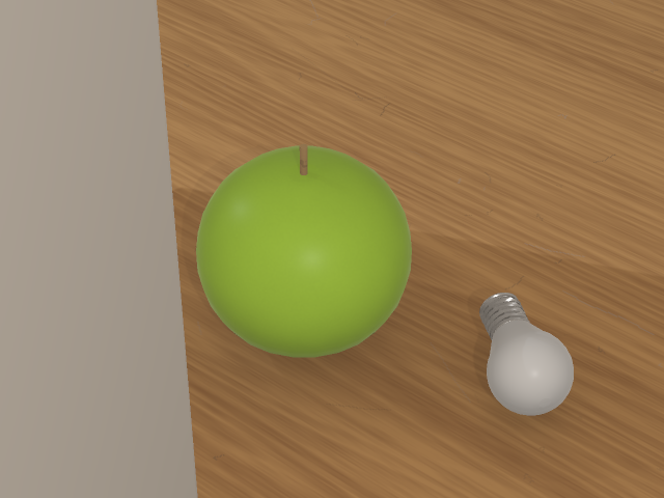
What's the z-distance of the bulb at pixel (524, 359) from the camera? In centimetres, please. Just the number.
42.5
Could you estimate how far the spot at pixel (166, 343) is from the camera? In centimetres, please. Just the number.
32.3
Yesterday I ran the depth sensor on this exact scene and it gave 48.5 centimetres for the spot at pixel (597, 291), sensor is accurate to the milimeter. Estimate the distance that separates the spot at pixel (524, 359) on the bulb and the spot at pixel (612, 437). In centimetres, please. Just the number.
3.9
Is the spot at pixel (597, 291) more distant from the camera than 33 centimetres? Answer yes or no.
Yes
